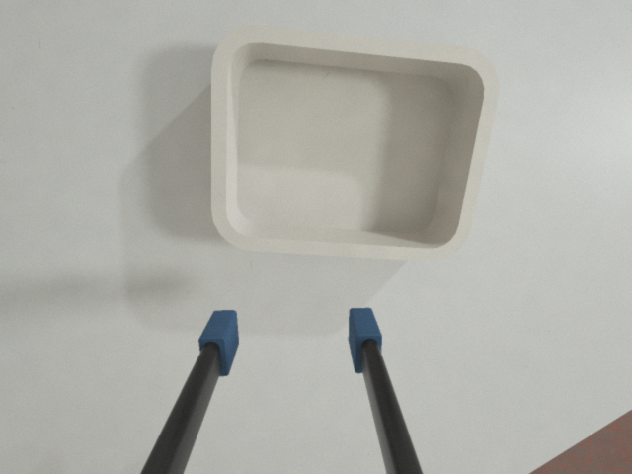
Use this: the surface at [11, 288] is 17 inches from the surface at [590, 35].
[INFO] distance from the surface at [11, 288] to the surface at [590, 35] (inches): 17
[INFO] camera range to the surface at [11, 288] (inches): 9.6
